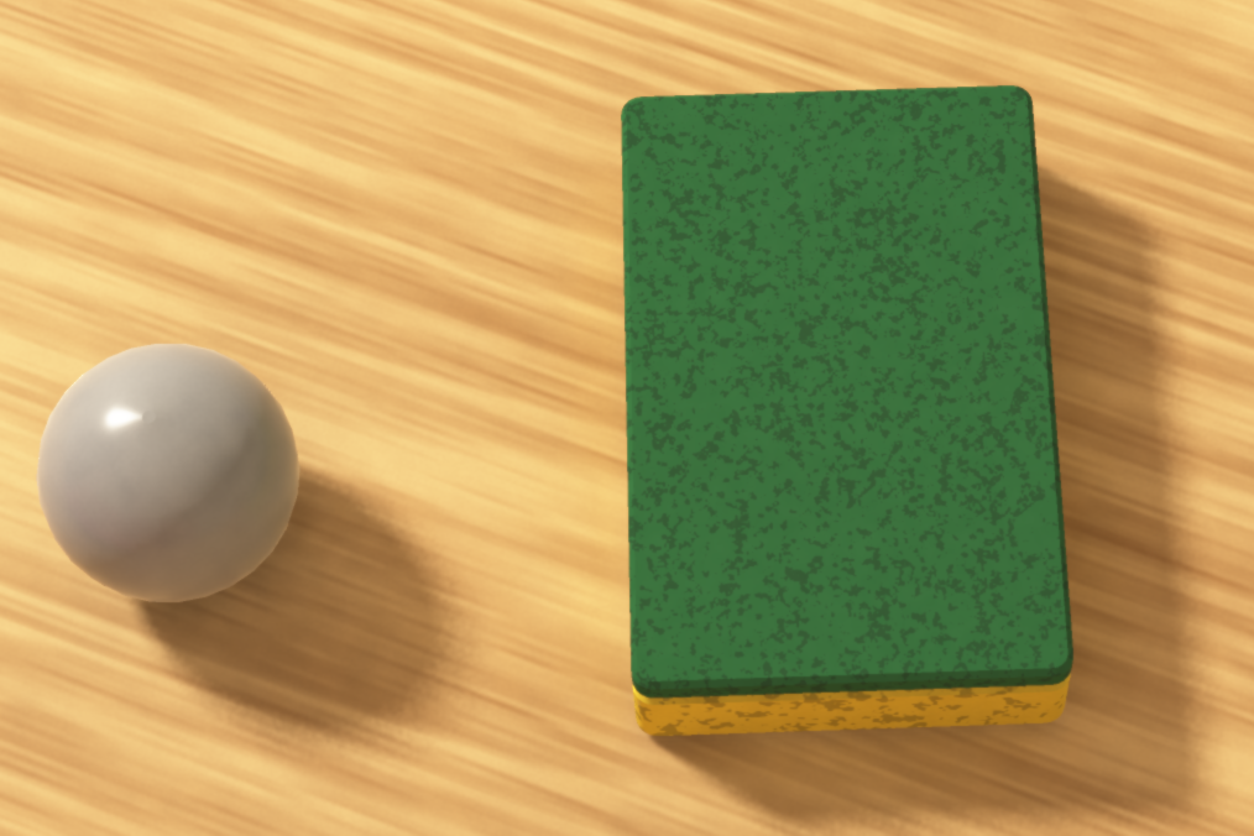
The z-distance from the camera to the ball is 595 millimetres.
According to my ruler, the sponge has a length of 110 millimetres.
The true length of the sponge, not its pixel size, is 110 millimetres.
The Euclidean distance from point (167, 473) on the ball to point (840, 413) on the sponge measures 109 millimetres.
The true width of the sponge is 70 millimetres.
